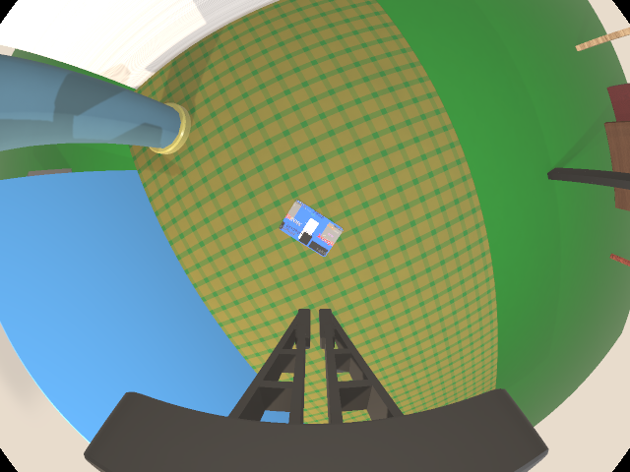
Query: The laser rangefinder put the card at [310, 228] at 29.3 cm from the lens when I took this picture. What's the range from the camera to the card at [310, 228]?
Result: 29.3 cm
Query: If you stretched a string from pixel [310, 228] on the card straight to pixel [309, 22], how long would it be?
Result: 28.8 cm
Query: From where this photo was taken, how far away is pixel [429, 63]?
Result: 64.6 cm
